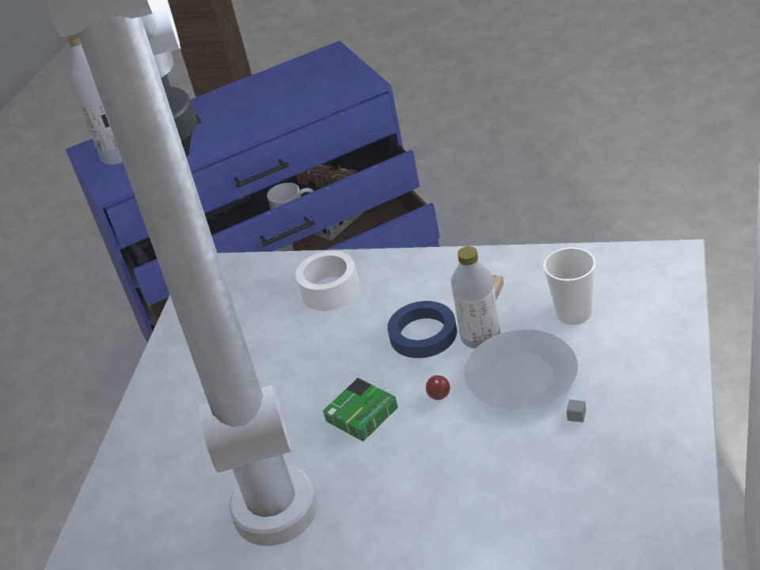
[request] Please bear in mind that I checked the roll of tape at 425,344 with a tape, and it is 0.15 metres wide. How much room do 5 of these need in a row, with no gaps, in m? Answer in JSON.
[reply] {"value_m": 0.75}
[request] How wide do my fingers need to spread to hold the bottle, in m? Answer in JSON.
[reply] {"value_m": 0.09}
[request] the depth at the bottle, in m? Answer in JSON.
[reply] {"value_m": 2.44}
